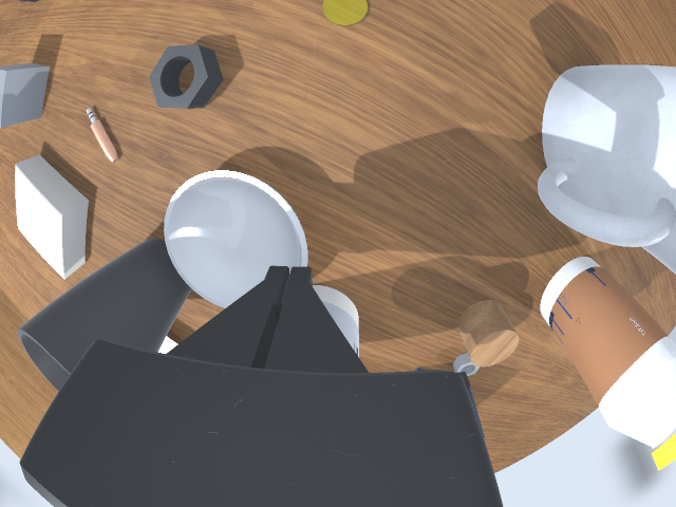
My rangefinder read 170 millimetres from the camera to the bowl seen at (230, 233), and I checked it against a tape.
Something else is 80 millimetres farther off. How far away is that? It works out to 250 millimetres.
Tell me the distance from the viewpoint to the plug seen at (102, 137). The plug seen at (102, 137) sits 134 millimetres from the camera.
